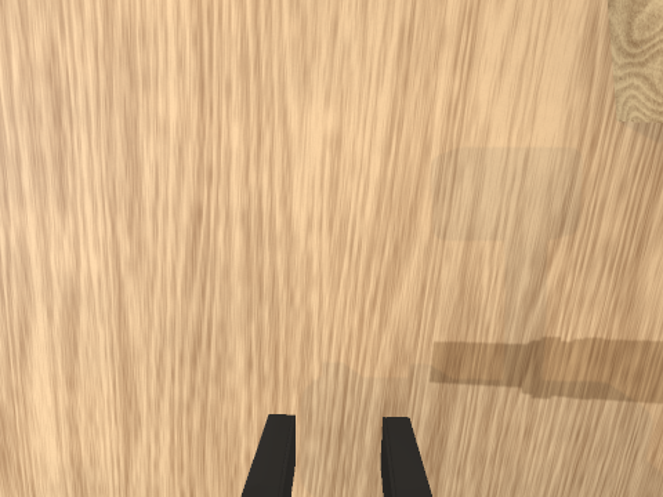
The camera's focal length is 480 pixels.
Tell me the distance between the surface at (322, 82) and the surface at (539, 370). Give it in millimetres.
146
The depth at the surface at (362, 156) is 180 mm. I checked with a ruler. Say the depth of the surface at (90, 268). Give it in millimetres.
194
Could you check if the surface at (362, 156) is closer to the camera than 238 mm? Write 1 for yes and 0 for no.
1
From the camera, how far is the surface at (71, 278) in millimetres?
196
